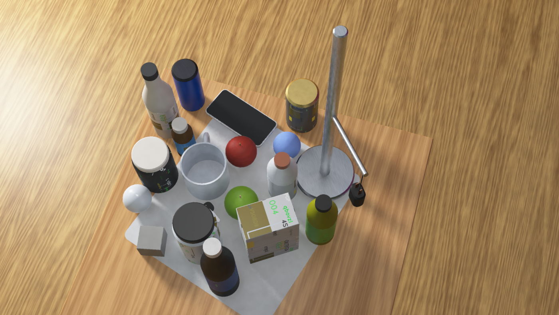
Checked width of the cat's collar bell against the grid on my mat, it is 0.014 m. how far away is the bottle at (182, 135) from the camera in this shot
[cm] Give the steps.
Actual size ≈ 4.1 cm
Edge pixels: (172, 139), (192, 132)
Size in the image = √((192 − 172)² + (139 − 132)²) = 21 px
Focal length ≈ 710 px
Distance from the camera = focal length × actual size ÷ size in the image = 710 × 4.1 ÷ 21 = 138.6 cm
